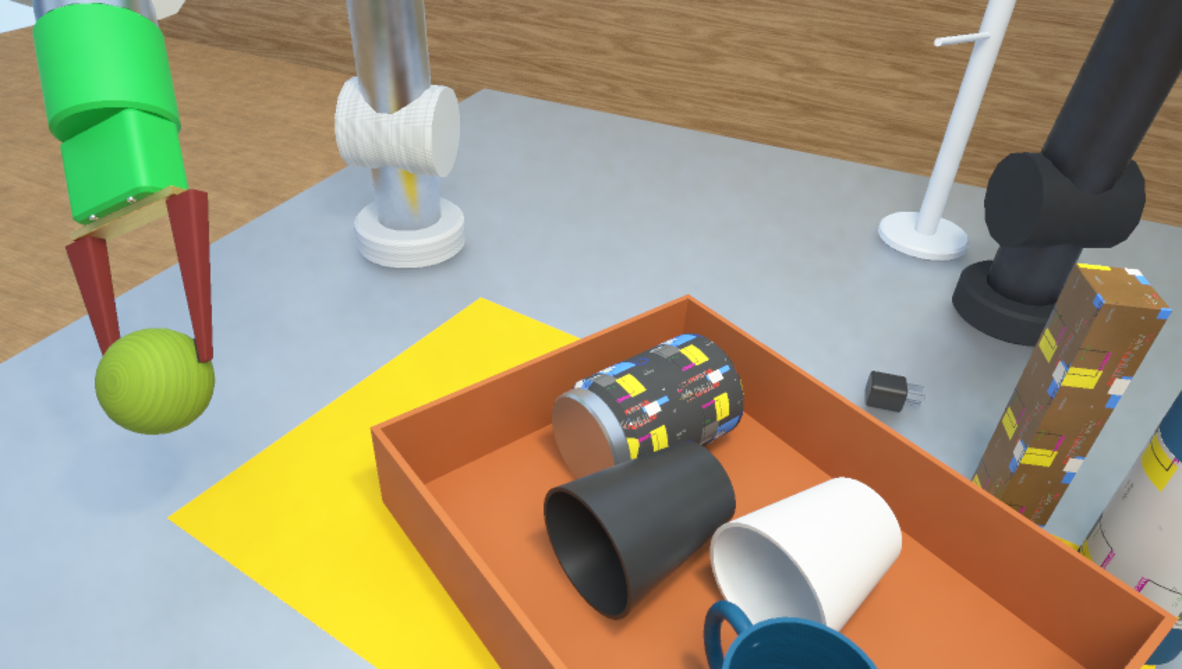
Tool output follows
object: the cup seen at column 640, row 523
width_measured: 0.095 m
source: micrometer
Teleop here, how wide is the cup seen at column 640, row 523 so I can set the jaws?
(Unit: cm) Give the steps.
Actual size ≈ 9.5 cm, as given
So the width is 9.5 cm.
